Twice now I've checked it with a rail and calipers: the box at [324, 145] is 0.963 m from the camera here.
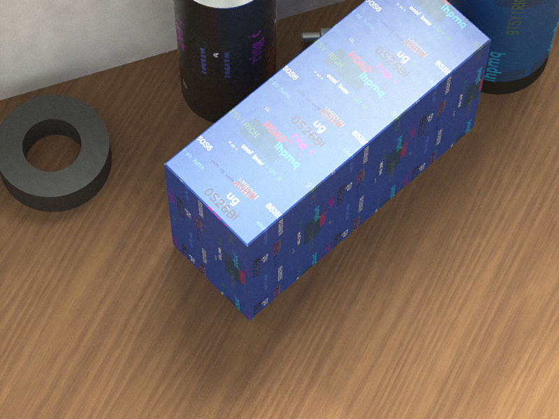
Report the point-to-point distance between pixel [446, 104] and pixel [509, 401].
0.158 m
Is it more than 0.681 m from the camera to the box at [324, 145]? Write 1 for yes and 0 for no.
1
